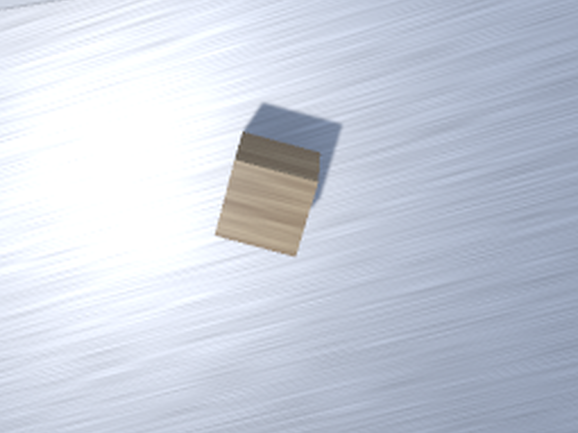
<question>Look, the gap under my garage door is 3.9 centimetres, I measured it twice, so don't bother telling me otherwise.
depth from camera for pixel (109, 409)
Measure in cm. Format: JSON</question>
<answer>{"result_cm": 37.7}</answer>
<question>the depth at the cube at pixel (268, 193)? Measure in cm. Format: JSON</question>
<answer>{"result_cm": 31.1}</answer>
